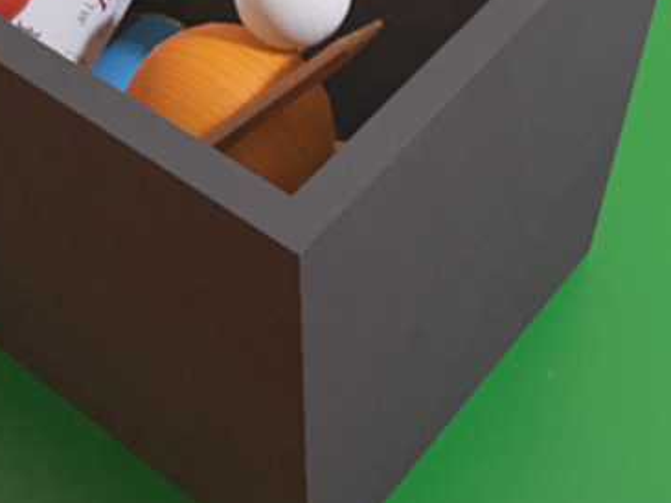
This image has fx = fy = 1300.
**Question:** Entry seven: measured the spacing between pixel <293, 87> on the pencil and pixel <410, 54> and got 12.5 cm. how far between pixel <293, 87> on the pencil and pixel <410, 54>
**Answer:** 12.5 cm

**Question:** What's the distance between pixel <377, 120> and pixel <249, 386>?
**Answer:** 10 cm

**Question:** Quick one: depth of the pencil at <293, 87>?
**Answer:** 43.8 cm

